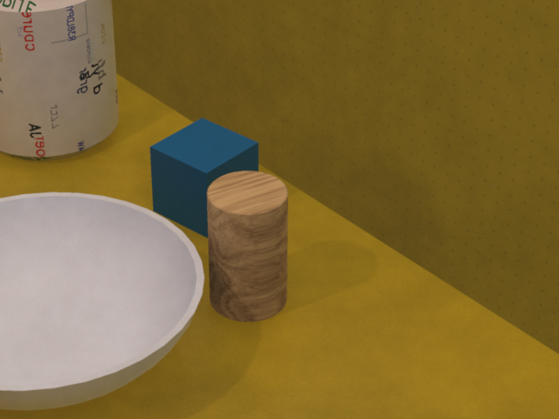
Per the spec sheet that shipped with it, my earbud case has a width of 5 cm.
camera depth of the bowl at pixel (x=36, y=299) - 59 cm
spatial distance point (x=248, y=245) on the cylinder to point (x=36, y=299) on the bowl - 10 cm
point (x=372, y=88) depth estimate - 105 cm
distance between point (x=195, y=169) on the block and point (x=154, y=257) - 5 cm
